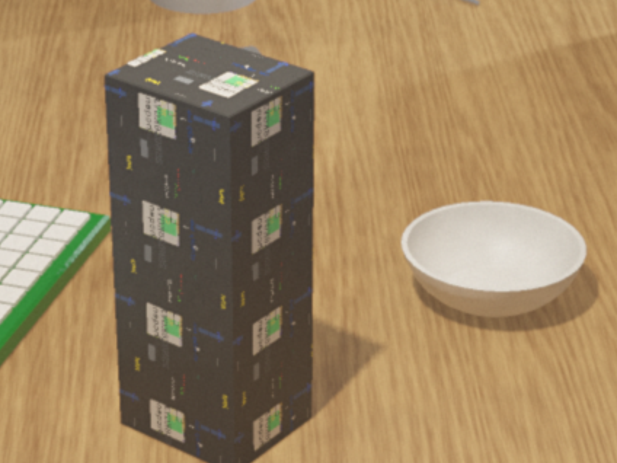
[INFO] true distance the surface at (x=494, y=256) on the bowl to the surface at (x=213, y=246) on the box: 29 centimetres
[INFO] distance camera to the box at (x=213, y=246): 95 centimetres
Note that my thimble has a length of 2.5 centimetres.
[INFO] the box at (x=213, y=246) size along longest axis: 21 centimetres
